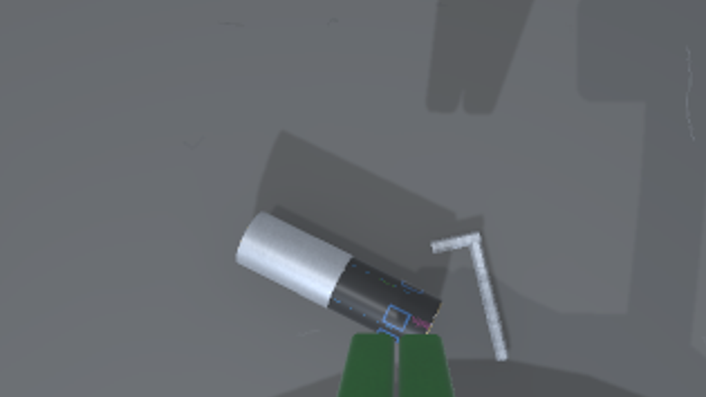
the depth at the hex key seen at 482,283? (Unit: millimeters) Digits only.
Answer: 196
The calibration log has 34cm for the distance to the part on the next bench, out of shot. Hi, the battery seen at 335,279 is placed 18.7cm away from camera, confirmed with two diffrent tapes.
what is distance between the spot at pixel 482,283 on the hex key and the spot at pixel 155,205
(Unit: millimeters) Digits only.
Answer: 87
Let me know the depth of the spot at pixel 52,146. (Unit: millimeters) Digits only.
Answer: 213
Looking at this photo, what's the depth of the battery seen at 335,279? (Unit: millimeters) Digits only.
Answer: 187
